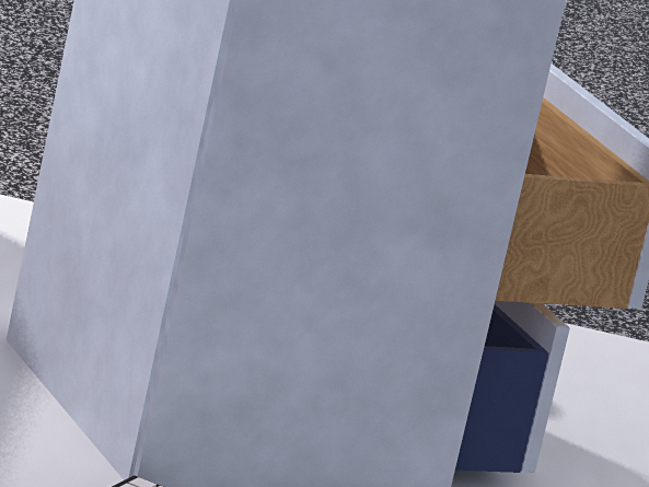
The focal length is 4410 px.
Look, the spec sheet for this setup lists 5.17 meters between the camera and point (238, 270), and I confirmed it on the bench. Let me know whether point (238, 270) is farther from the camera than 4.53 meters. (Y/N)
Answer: Y.
